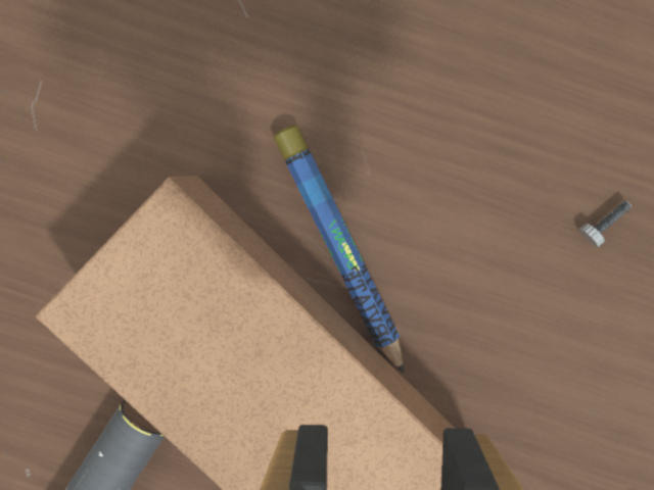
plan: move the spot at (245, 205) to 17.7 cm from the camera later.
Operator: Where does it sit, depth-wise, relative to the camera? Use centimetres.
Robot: 23 cm
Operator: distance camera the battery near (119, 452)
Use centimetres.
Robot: 22.1 cm
